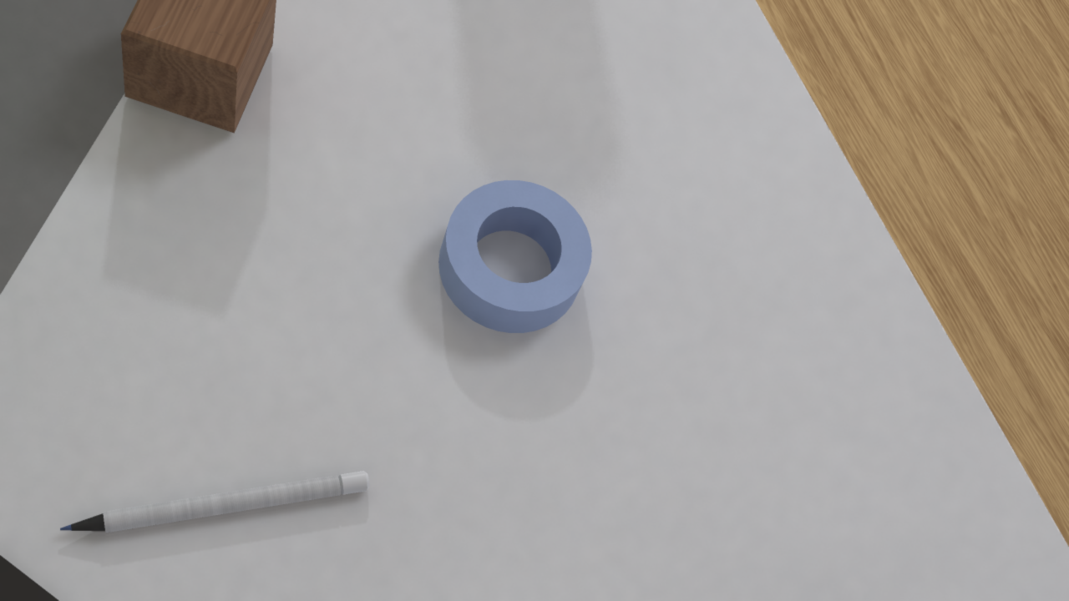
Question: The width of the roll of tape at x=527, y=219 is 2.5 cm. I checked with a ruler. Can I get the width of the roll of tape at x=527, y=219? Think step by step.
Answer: True size = 2.5 cm (given)
There's nothing to calculate: the width is 2.5 cm.
